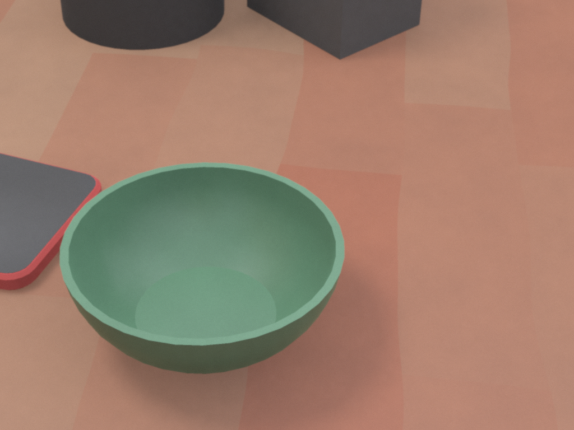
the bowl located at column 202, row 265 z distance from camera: 0.416 m.
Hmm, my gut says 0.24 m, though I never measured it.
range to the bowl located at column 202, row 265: 0.416 m.
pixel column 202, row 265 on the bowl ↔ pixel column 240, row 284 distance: 0.018 m.
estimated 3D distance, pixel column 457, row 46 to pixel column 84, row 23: 0.193 m.
